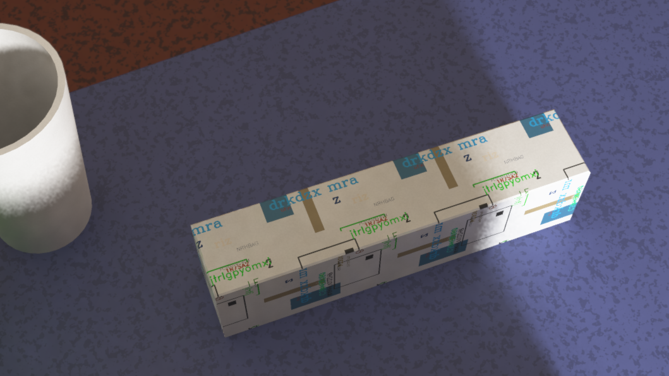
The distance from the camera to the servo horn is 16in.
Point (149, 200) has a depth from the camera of 20in.
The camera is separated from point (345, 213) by 18in.
